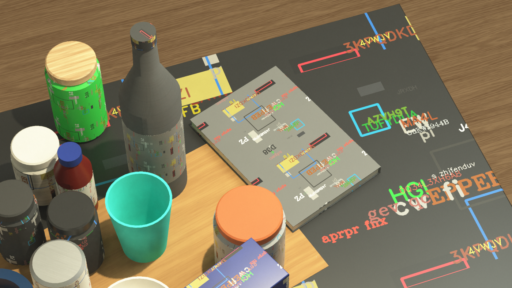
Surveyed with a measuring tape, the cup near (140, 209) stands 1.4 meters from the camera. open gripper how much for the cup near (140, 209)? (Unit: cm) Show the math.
Distance from the camera = 140.0 cm (your figure)
Edges: (114, 227), (171, 204)
Span in pixels = √((171 − 114)² + (227 − 204)²) = 61 px
Focal length ≈ 1330 px
Actual span = distance from the camera × span in pixels ÷ focal length = 140.0 × 61 ÷ 1330 = 6.4 cm
